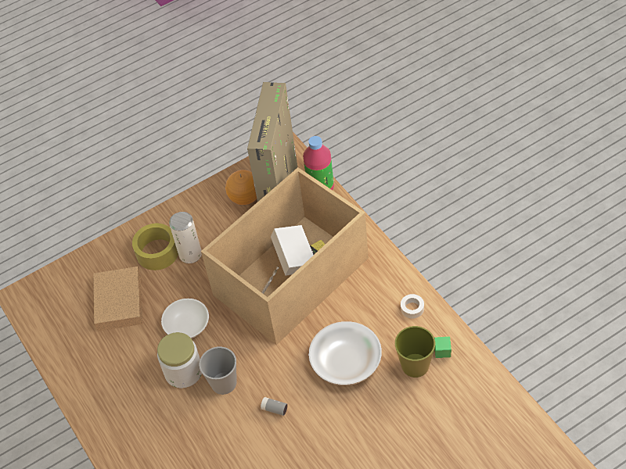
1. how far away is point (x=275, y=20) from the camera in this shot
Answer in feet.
Approximately 14.3ft
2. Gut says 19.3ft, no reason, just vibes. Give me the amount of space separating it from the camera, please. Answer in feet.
Approximately 14.3ft
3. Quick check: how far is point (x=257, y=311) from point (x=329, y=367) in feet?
Approximately 0.6ft
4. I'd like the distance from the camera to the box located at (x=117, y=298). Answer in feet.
Approximately 8.1ft
